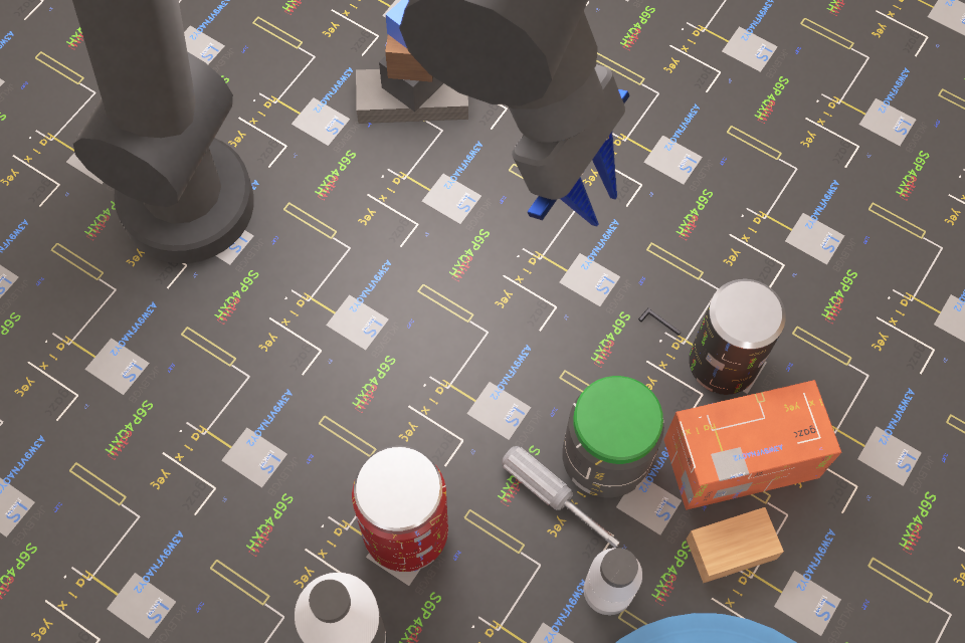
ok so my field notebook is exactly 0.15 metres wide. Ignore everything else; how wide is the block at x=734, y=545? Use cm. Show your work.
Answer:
Distance from the camera ~ 113.5 cm
Edge pixels: (726, 520), (742, 569)
Size in the image = sqrt((742 - 726)**2 + (569 - 520)**2) = 52 px
Focal length ~ 1300 px
True size = distance from the camera * size in the image / focal length = 113.5 * 52 / 1300 = 4.5 cm
